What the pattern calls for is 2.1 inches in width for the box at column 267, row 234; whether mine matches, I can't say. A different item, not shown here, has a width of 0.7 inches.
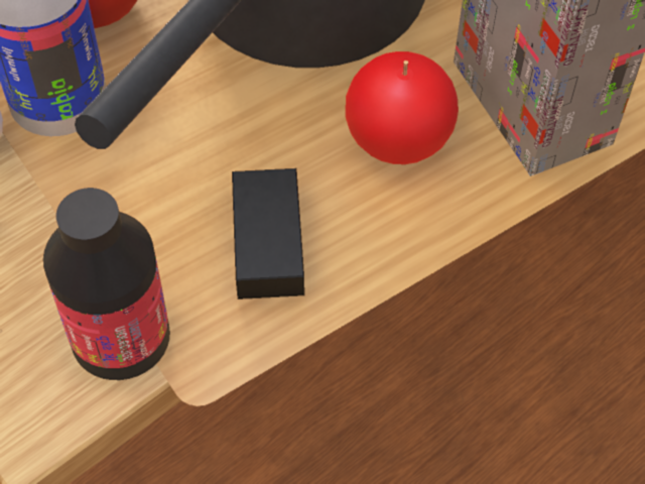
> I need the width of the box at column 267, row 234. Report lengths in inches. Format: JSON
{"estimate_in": 1.5}
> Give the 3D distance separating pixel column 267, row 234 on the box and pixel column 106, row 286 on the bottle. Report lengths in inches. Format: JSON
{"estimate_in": 5.1}
